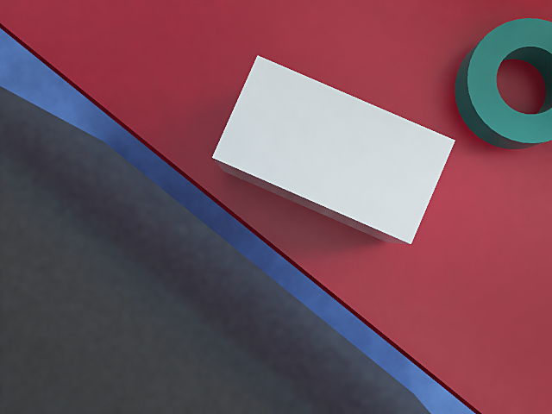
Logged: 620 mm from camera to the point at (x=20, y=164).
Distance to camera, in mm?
620 mm
